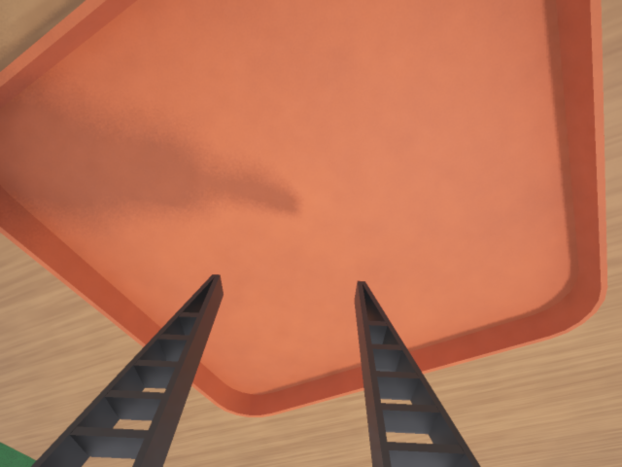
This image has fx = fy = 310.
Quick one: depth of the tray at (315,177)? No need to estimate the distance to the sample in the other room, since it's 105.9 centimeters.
17.8 centimeters.

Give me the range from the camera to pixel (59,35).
12.6 centimeters.

